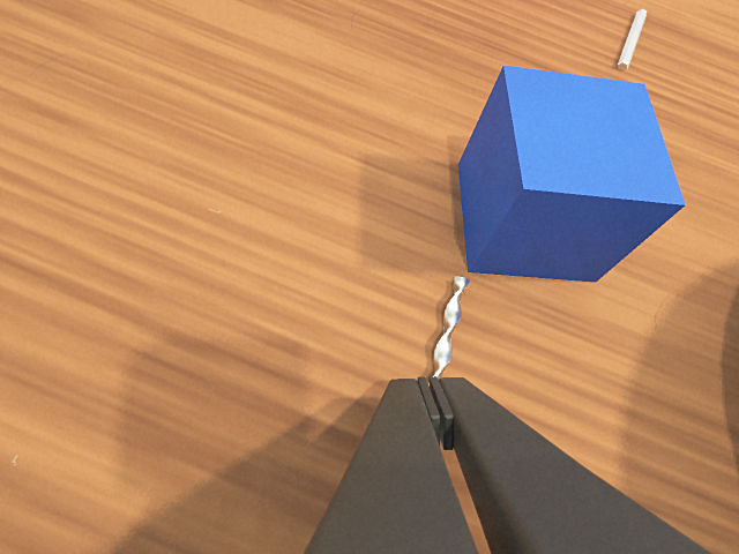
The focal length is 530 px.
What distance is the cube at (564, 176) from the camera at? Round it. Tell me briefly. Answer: 14 centimetres or so.
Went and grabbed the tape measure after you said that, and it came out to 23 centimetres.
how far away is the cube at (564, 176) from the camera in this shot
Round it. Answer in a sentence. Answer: The camera is 23 centimetres from the cube at (564, 176).
